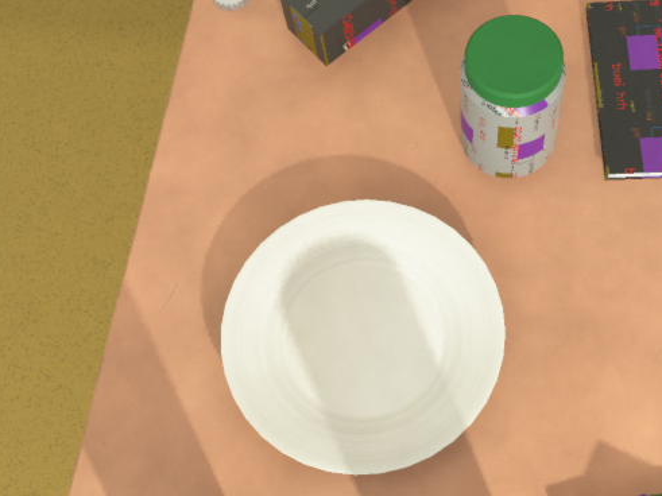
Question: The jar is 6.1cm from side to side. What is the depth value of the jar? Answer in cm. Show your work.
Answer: Actual span ~ 6.1 cm (as stated)
Endpoints: (460, 96), (561, 96)
Apparent span = 561 - 460 = 101 px
Focal length ~ 1090 px
Depth = focal length * actual span / apparent span = 1090 * 6.1 / 101 = 65.8 cm
